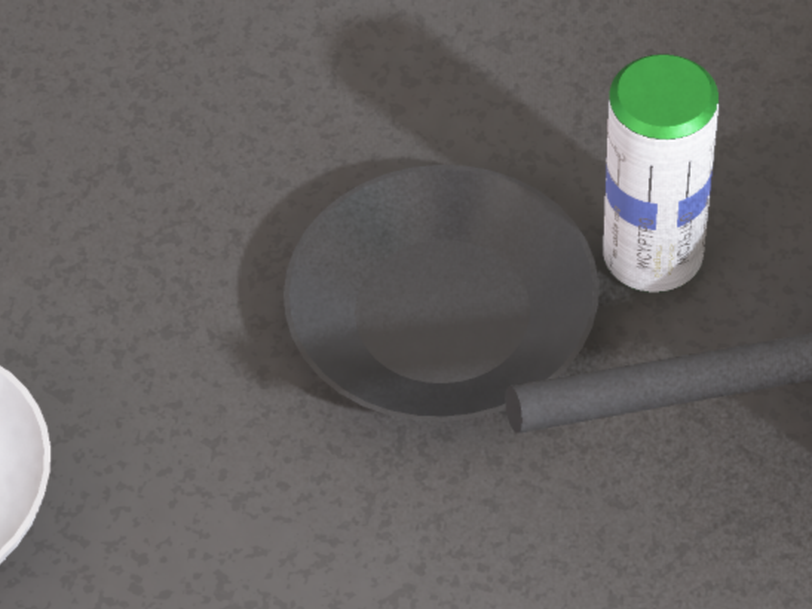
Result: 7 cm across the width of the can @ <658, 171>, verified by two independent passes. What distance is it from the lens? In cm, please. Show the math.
Physical span ≈ 7.0 cm (as stated)
Opposite edges: (606, 171), (709, 175)
Apparent span = √((709 - 606)² + (175 - 171)²) = 103 px
Focal length ≈ 2390 px
Distance = focal length · physical span / apparent span = 2390 · 7.0 / 103 = 162.4 cm
